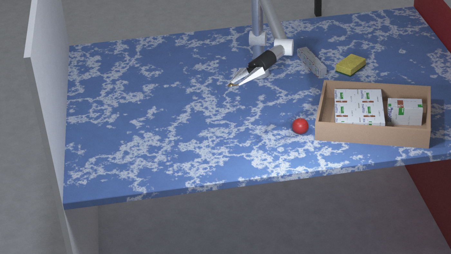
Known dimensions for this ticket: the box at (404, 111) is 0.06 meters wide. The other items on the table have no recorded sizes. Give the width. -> 0.06 meters
